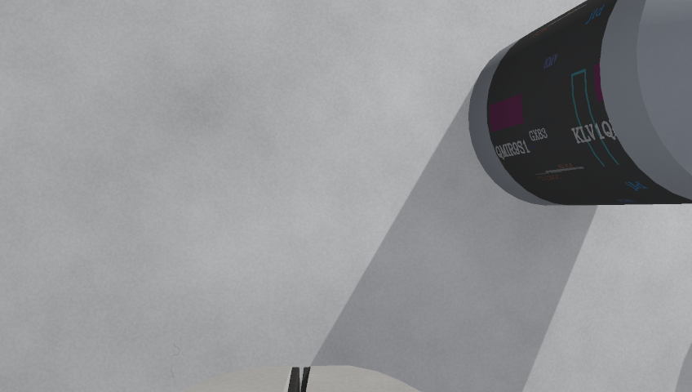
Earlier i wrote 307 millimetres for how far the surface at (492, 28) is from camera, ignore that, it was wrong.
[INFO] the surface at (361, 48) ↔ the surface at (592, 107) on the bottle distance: 85 millimetres
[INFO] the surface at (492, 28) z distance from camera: 215 millimetres
